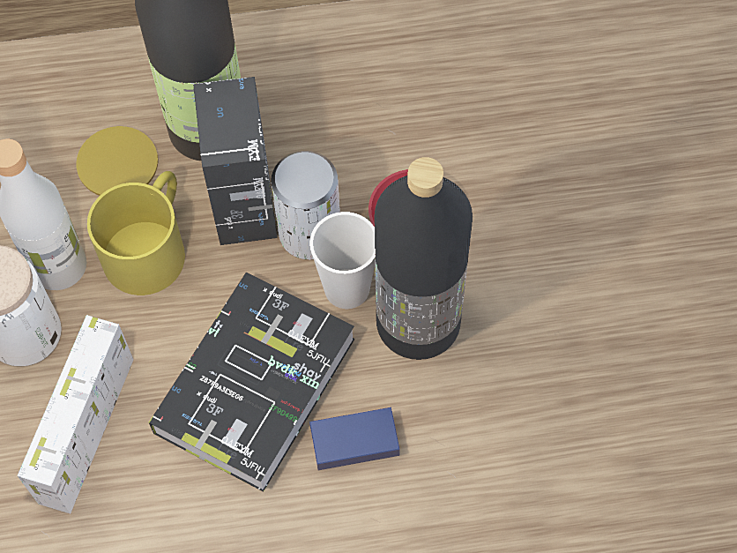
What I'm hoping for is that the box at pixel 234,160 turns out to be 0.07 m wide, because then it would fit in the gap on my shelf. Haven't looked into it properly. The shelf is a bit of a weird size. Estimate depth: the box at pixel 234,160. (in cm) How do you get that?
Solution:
Real span ≈ 6.1 cm
Edge pixels: (201, 165), (265, 157)
Apparent span = √((265 - 201)² + (165 - 157)²) = 64 px
Focal length ≈ 1460 px
Depth = focal length × real span / apparent span = 1460 × 6.1 / 64 = 139.2 cm
